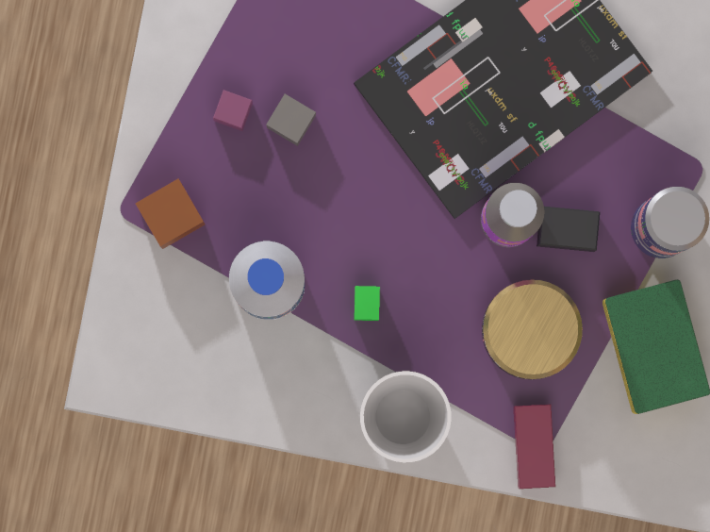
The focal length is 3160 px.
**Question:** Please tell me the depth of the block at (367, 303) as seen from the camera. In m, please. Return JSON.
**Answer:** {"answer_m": 2.7}

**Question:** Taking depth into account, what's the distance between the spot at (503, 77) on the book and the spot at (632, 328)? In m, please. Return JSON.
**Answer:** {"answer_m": 0.24}

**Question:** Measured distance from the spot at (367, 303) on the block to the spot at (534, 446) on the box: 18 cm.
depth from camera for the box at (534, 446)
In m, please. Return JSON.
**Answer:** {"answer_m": 2.58}

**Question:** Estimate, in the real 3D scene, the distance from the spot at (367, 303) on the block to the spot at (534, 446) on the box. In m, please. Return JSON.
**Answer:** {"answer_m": 0.18}

